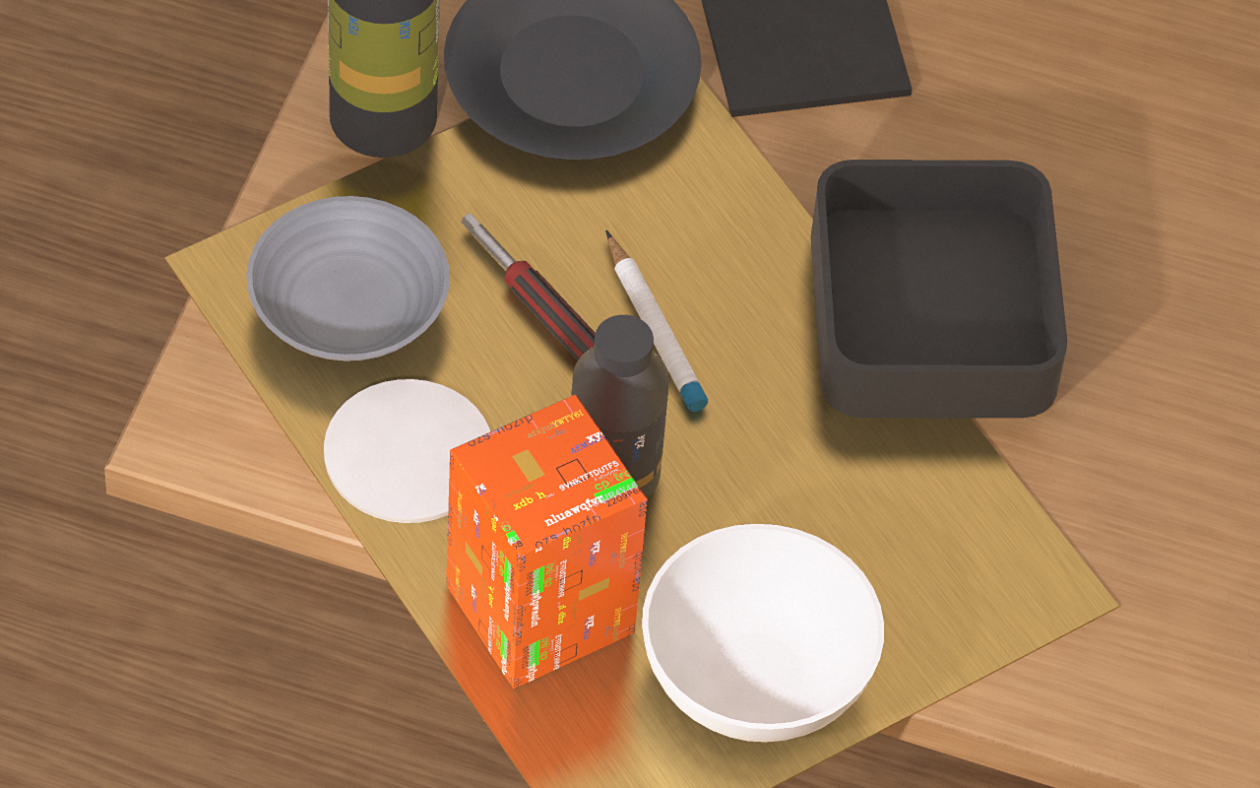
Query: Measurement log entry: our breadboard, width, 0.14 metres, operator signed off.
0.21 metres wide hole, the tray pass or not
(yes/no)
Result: Yes
